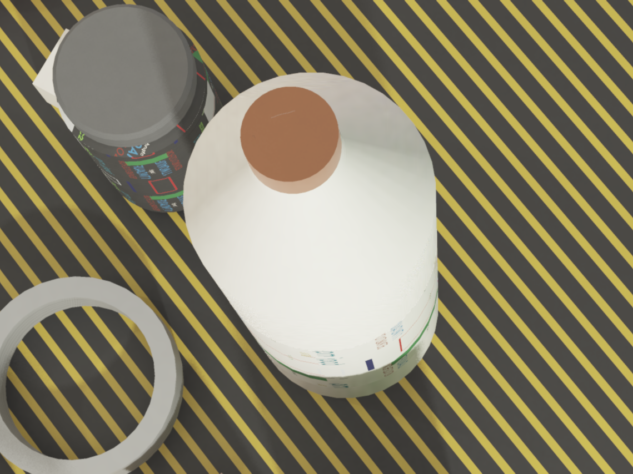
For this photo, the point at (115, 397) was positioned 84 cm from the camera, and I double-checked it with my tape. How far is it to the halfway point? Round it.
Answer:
42 cm
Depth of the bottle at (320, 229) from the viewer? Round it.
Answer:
approximately 57 cm
